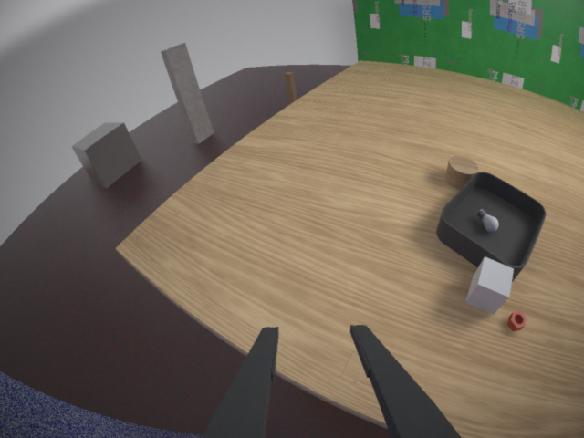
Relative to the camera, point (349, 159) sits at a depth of 0.467 m.
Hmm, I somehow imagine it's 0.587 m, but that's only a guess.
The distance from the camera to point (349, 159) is 0.467 m.
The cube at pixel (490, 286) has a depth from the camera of 0.211 m.
